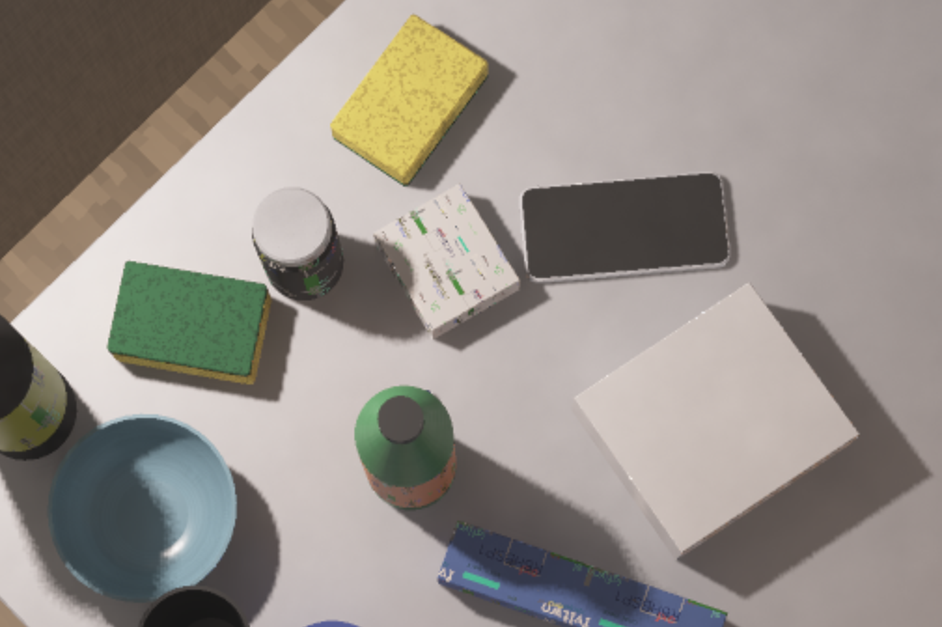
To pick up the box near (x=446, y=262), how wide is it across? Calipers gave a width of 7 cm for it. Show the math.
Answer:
Physical span: about 7.0 cm (as stated)
There's nothing to calculate: the width is 7.0 cm.
